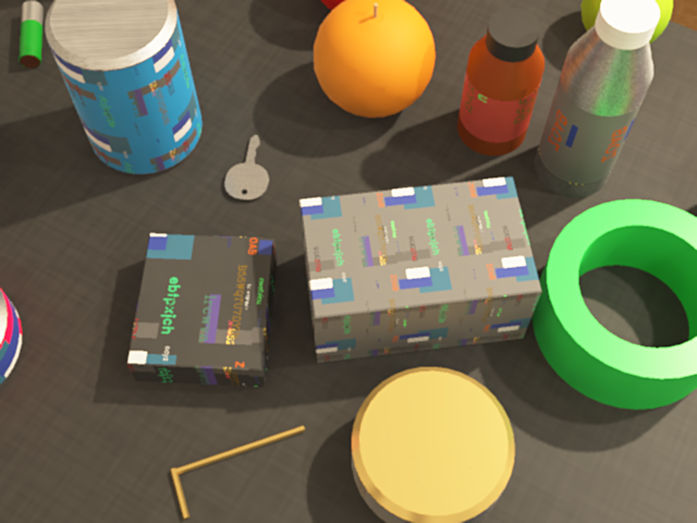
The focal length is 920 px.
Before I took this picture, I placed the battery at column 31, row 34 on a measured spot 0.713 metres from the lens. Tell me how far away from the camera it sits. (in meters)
0.713 metres.
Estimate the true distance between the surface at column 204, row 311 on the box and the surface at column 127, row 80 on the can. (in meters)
~0.152 metres.
